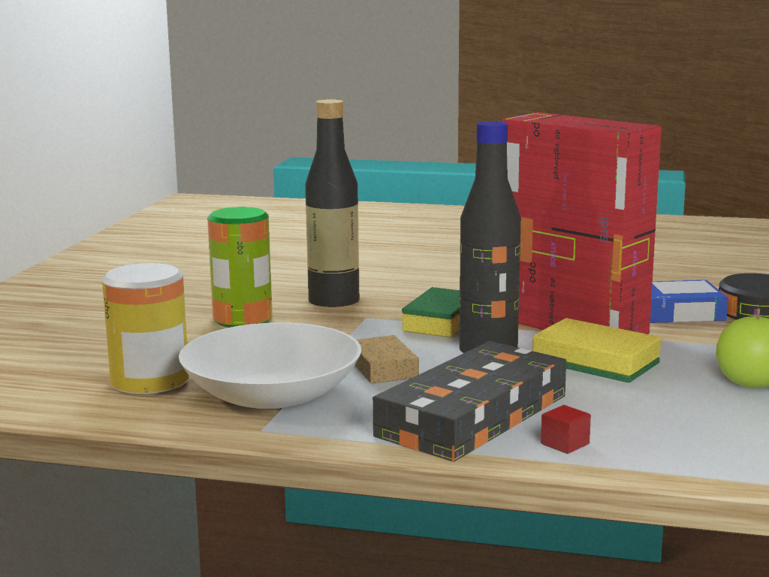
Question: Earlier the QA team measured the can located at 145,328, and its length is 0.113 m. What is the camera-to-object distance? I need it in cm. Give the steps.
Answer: Real span = 11.3 cm (given)
Endpoints: (141, 264), (151, 395)
Span in the image = sqrt((151 - 141)**2 + (395 - 264)**2) = 131 px
Focal length ~ 1180 px
Distance = focal length * real span / span in the image = 1180 * 11.3 / 131 = 101.8 cm
